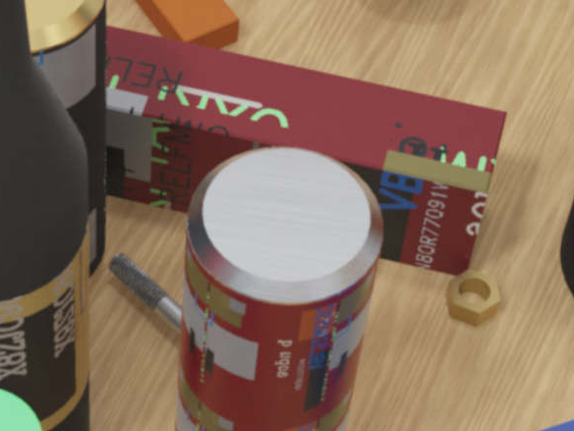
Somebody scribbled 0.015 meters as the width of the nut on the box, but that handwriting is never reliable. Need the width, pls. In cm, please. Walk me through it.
Distance from the camera ≈ 67.9 cm
Endpoints: (447, 288), (498, 307)
Size in the image = √((498 − 447)² + (307 − 288)²) = 54 px
Focal length ≈ 2010 px
Physical size = distance from the camera × size in the image / focal length = 67.9 × 54 / 2010 = 1.8 cm
